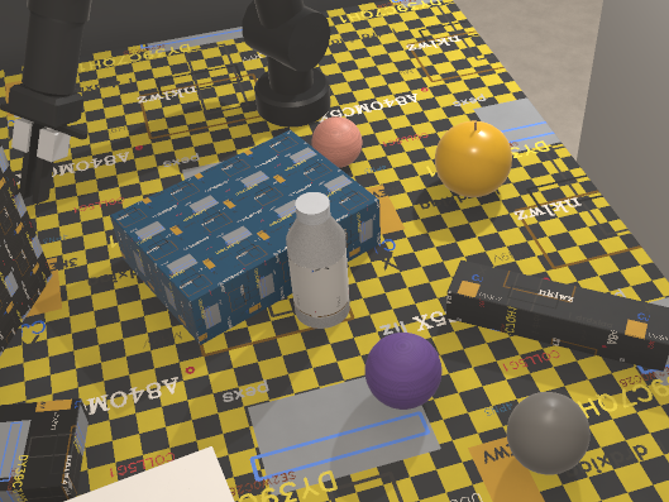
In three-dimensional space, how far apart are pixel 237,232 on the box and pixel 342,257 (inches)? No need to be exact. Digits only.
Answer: 5
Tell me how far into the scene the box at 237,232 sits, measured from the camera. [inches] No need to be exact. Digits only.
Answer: 35
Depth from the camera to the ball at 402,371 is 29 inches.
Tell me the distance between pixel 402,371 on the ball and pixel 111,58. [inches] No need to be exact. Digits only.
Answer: 27
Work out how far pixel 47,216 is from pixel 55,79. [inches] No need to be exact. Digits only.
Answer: 8
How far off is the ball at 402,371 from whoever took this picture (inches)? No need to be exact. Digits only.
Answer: 29
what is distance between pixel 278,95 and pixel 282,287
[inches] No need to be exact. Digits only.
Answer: 12
